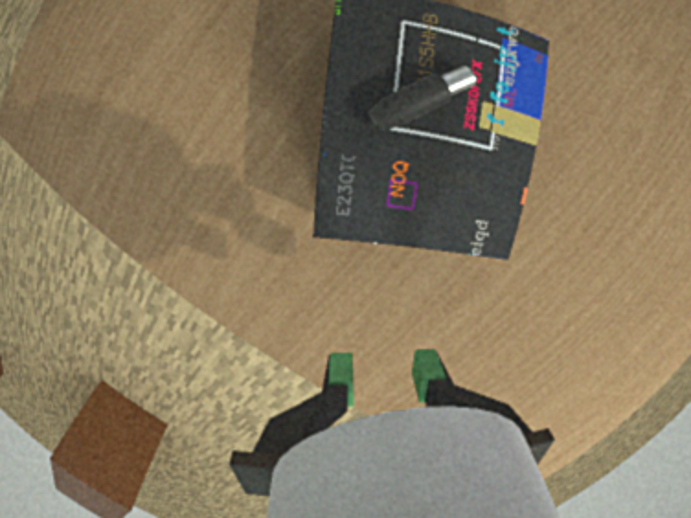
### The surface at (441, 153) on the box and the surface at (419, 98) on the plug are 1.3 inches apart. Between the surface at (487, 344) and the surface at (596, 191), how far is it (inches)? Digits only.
6.3

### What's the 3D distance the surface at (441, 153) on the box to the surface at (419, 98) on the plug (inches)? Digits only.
1.3

